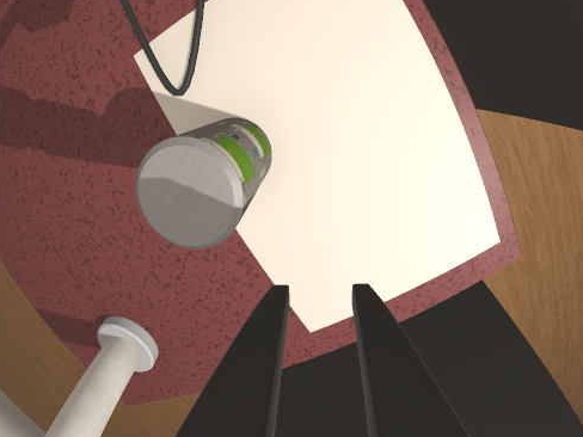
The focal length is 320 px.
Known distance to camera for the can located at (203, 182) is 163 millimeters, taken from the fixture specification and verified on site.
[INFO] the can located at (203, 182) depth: 163 millimeters
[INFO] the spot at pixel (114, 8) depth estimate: 232 millimeters
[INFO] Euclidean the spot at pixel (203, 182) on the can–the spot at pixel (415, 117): 191 millimeters
